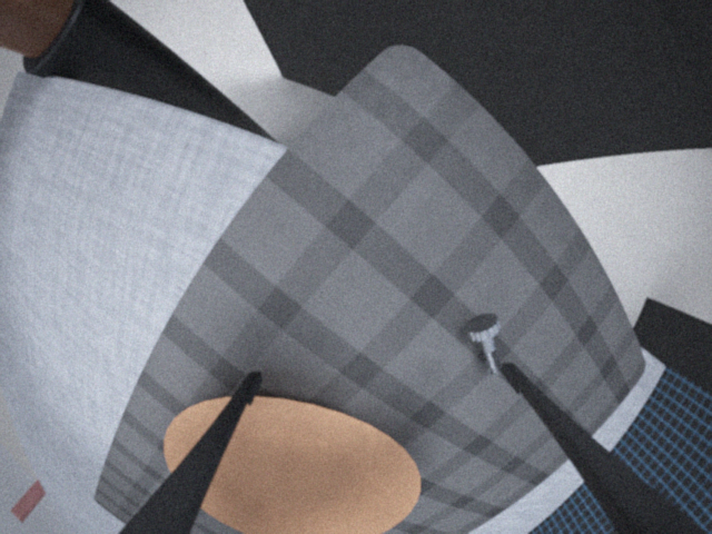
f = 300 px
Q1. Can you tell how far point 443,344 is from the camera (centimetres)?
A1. approximately 16.1 cm

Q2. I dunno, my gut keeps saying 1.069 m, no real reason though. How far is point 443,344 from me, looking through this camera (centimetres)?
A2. approximately 16.1 cm

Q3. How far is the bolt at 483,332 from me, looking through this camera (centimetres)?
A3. approximately 14 cm

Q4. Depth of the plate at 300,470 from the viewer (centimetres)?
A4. approximately 17.5 cm

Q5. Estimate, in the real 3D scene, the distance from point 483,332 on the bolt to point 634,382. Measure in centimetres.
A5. approximately 22.5 cm

